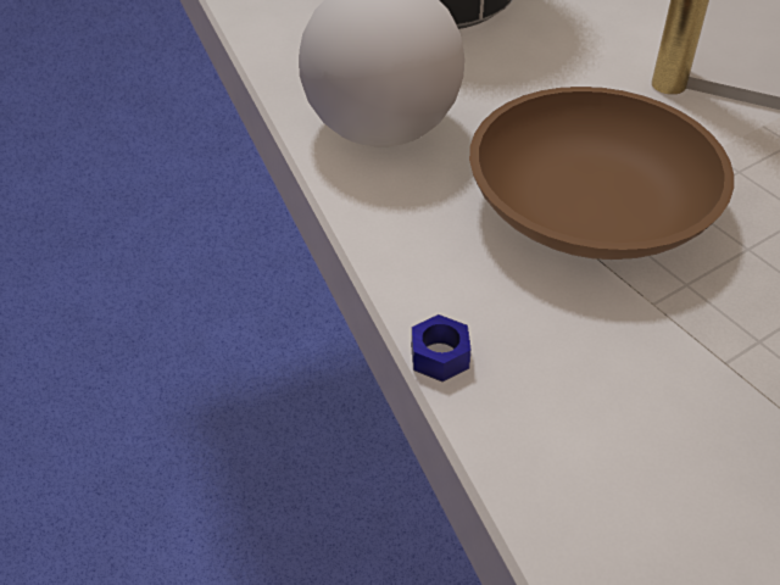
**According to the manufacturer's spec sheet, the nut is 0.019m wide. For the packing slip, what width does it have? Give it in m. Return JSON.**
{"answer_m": 0.019}

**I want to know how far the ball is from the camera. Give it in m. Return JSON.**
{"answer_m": 0.351}

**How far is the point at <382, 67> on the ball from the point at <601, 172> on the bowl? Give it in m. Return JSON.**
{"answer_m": 0.096}

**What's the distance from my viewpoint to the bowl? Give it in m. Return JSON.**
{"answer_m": 0.379}

